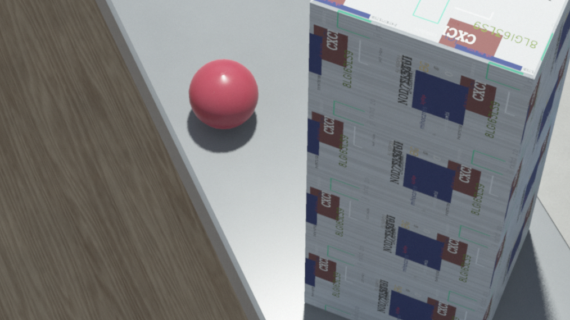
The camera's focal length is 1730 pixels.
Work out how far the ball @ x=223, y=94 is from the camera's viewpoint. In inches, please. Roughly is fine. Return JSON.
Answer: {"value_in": 30}
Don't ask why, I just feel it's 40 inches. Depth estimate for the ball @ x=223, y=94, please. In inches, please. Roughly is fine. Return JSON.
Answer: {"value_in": 30}
